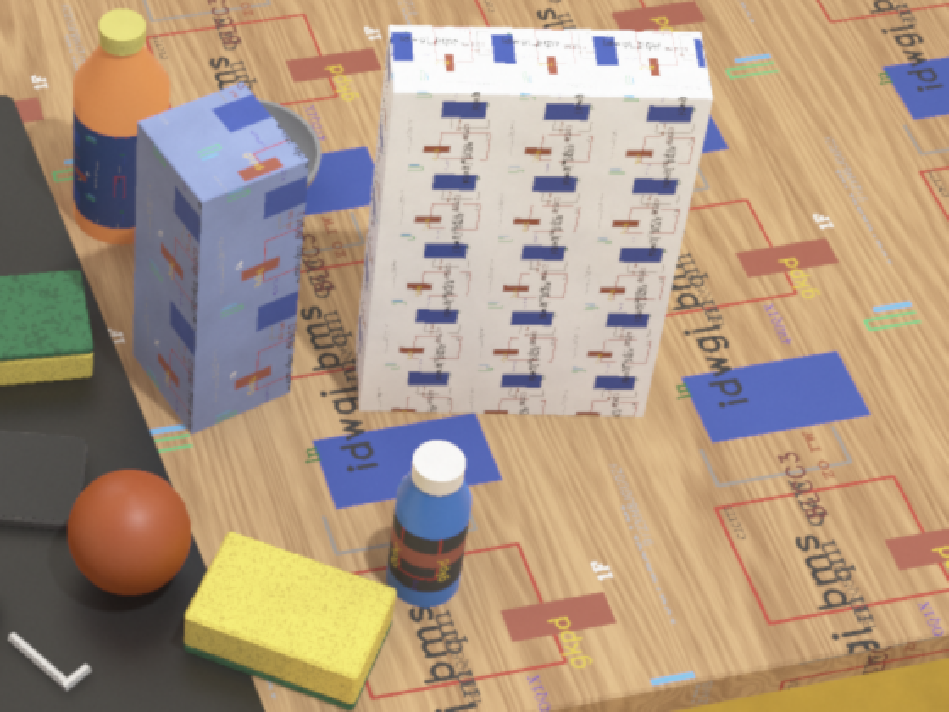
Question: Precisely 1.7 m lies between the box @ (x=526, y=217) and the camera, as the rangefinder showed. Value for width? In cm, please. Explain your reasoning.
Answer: Depth ≈ 170.0 cm (as stated)
Opposite edges: (372, 204), (682, 237)
Size in pixels = √((682 − 372)² + (237 − 204)²) = 312 px
Focal length ≈ 2820 px
Physical size = depth × size in pixels ÷ focal length = 170.0 × 312 ÷ 2820 = 18.8 cm
